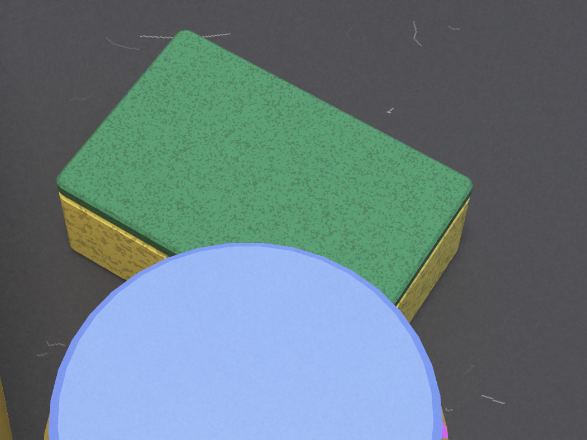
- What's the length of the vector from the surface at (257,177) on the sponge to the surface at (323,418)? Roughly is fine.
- about 16 centimeters
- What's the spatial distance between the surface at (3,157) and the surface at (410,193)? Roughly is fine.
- about 14 centimeters
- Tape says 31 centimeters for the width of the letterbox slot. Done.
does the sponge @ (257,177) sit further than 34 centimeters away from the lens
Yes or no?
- yes
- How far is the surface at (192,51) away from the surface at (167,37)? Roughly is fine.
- about 6 centimeters
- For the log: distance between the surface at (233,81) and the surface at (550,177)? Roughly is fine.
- about 11 centimeters
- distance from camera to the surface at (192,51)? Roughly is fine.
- about 48 centimeters
